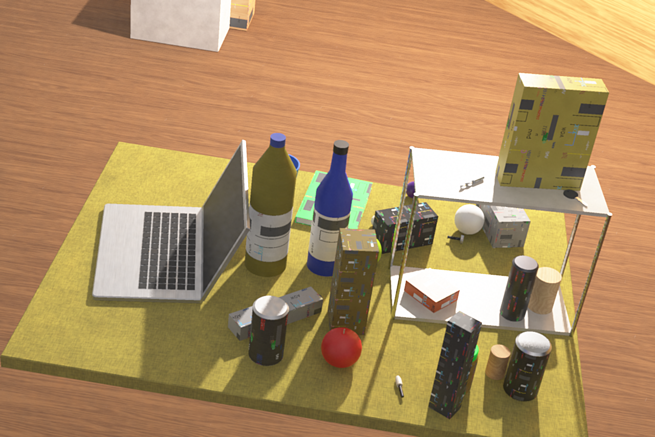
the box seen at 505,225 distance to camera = 7.8 ft
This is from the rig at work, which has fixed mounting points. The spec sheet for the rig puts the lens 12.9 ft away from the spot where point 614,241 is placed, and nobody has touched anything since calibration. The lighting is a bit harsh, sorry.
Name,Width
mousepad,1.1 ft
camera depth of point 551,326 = 7.7 ft
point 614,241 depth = 12.9 ft
